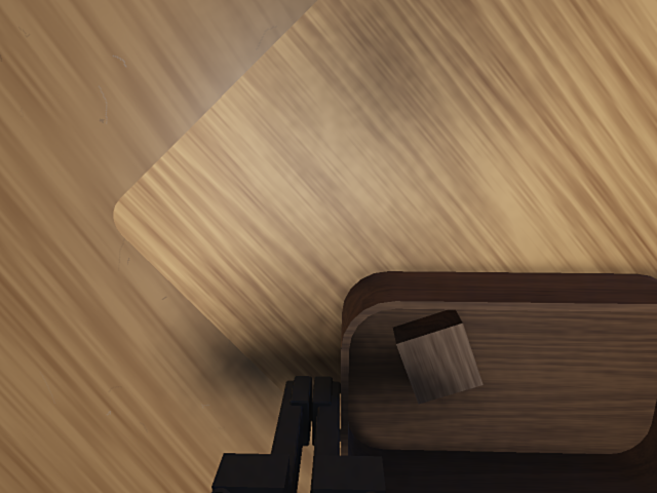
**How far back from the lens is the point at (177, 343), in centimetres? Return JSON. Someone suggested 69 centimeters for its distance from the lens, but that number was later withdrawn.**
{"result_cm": 19.1}

